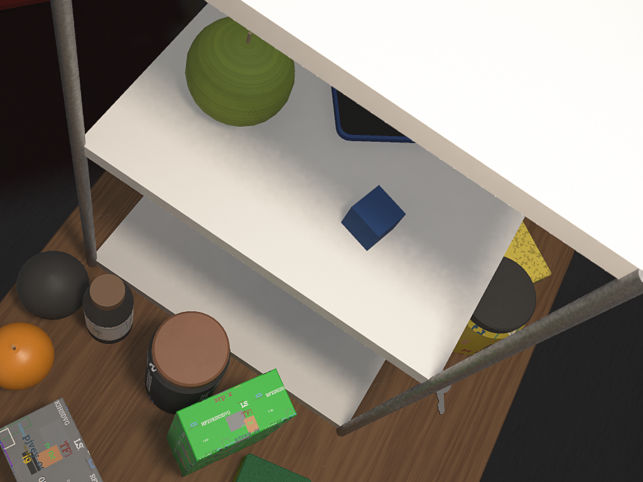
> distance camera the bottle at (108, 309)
66.7 cm
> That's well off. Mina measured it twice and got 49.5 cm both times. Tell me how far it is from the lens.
49.5 cm
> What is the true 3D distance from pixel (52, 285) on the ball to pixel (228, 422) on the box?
16.9 cm
